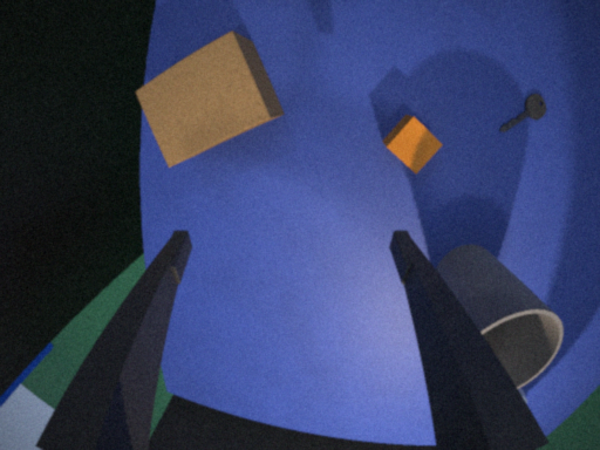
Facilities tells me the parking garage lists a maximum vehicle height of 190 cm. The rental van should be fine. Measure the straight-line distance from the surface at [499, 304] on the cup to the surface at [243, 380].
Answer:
33.3 cm
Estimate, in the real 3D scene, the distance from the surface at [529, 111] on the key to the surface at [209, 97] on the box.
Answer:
24.9 cm
